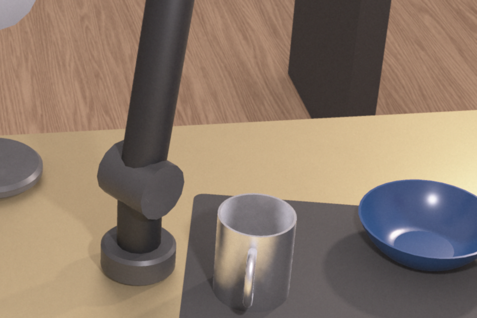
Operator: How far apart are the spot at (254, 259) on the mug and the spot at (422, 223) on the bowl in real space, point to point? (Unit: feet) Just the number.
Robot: 1
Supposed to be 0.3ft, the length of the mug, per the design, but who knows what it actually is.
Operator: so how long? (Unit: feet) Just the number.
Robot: 0.4
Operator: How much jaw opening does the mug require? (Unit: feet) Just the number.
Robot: 0.3
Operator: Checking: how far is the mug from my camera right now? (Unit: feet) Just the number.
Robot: 4.6
